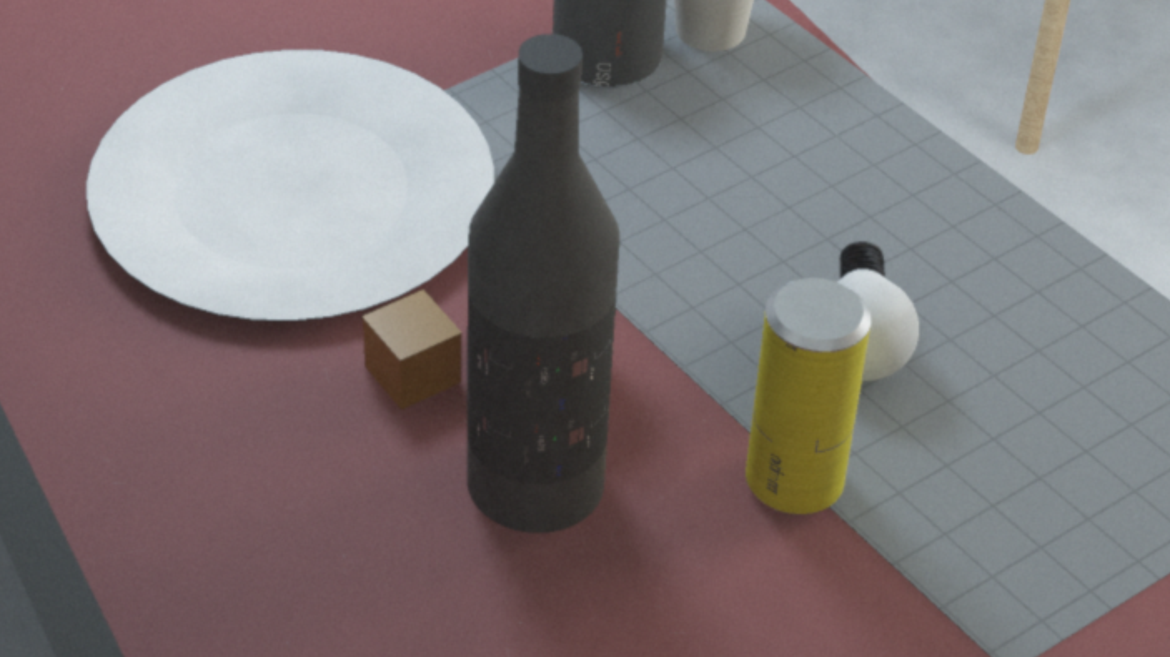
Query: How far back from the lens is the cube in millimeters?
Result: 1324mm
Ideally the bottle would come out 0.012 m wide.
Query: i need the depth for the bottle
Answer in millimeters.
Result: 1163mm
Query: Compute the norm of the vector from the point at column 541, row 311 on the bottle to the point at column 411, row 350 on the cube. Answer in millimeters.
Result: 174mm
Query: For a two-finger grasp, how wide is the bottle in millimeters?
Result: 74mm
